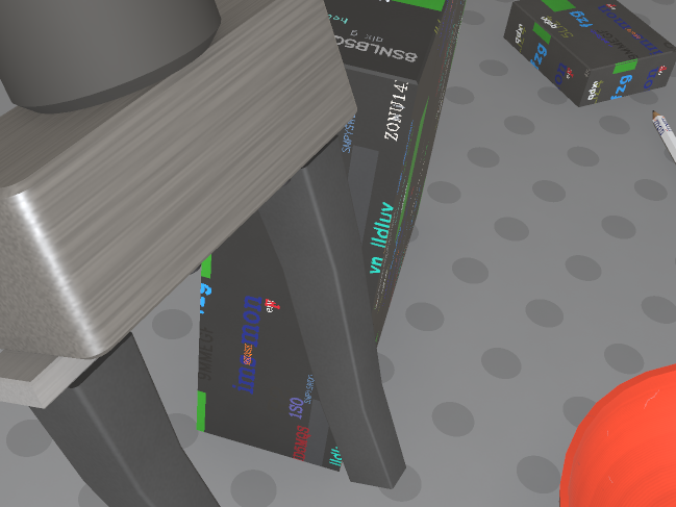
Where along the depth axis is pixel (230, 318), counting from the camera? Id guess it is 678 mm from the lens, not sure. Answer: around 365 mm
